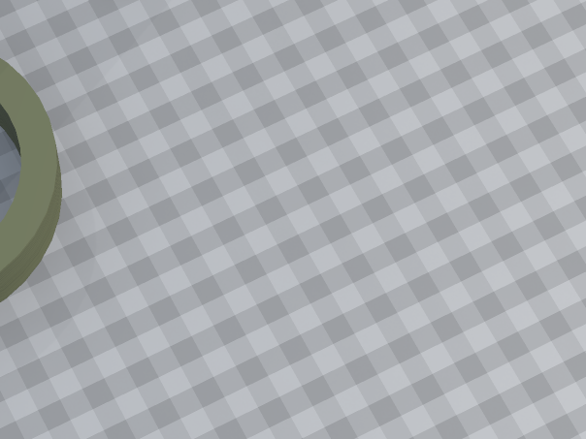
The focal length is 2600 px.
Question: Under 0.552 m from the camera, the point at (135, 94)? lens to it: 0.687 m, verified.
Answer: No

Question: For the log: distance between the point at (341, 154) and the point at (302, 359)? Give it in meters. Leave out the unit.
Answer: 0.058

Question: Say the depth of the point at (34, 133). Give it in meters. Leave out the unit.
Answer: 0.662

